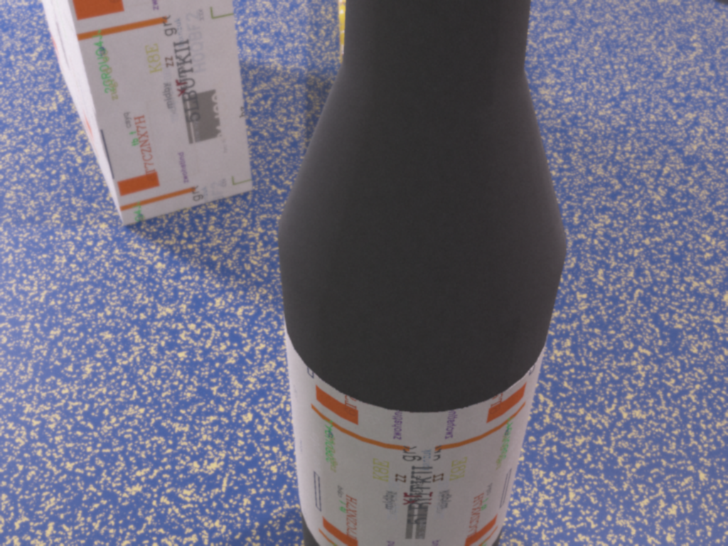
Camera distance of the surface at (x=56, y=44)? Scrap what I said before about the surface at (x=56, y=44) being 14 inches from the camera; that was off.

17.8 inches.

